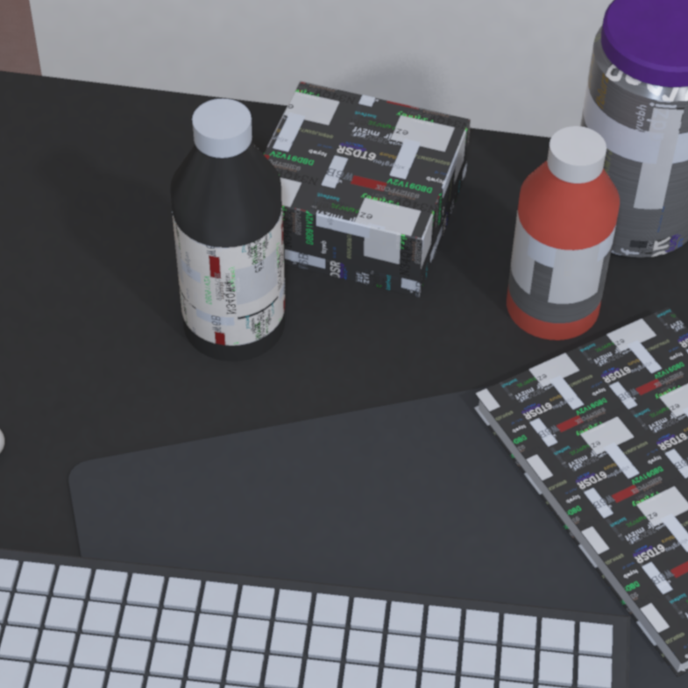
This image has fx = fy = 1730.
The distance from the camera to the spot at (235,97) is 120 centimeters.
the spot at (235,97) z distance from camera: 120 centimeters
